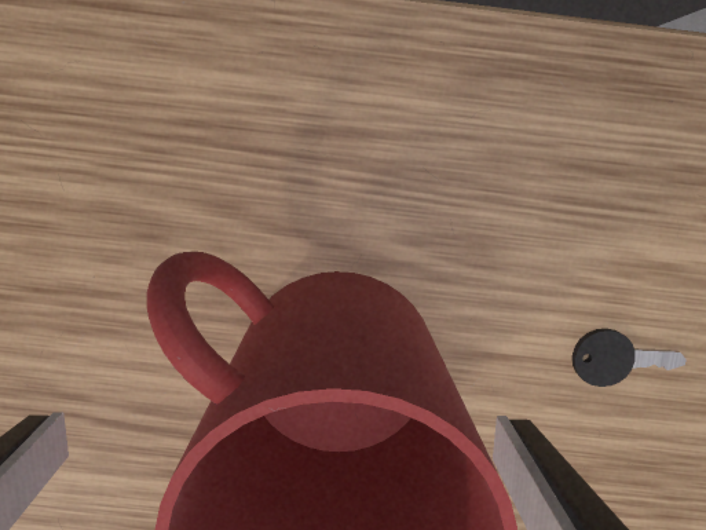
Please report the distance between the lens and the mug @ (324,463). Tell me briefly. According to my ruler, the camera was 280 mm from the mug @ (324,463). That's 280 mm.
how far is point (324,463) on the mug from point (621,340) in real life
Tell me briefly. Straight line: 166 mm.
